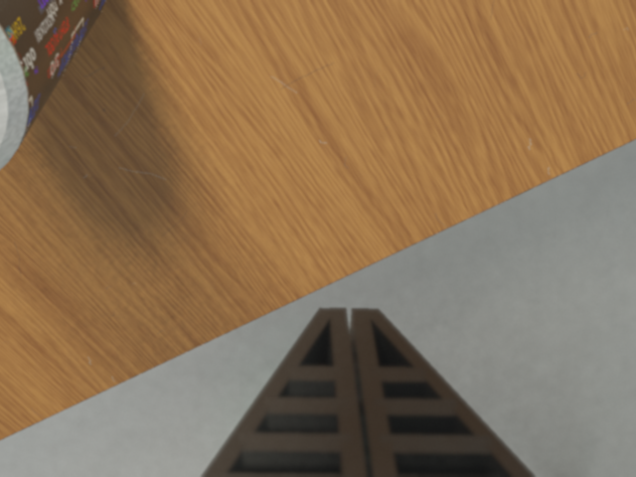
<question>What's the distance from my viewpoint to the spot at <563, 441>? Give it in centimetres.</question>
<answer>160.7 cm.</answer>
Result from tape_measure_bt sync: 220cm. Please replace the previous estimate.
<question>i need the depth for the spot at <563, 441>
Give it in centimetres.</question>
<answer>220 cm.</answer>
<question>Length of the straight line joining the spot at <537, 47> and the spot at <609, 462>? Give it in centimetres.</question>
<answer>209.1 cm.</answer>
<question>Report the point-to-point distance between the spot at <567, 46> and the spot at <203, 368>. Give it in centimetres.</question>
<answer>168.1 cm.</answer>
